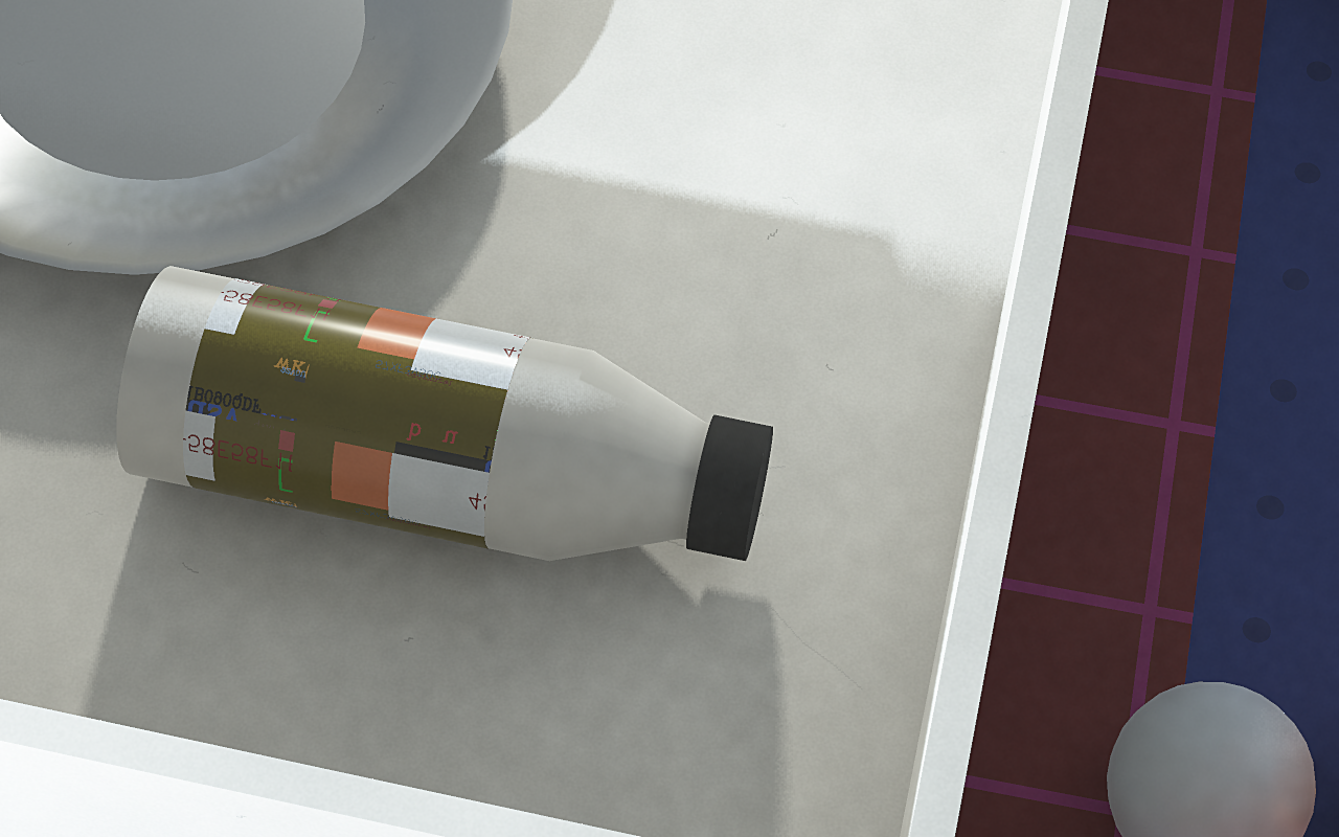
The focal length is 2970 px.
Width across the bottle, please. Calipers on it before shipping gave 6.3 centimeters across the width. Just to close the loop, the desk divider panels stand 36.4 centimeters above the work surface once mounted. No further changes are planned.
6.3 centimeters
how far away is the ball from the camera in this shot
81.2 centimeters
